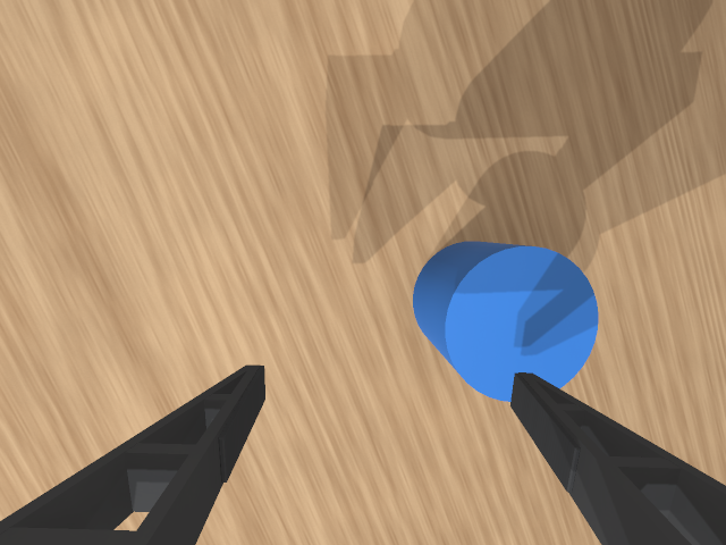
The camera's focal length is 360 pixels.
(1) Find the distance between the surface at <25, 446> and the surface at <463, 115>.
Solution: 27.6 centimetres.
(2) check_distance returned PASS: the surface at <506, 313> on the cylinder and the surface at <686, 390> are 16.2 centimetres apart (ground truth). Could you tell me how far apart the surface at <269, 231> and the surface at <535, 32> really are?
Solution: 16.5 centimetres.
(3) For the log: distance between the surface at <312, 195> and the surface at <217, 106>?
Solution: 6 centimetres.
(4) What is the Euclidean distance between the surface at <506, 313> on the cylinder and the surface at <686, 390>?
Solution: 16.2 centimetres.
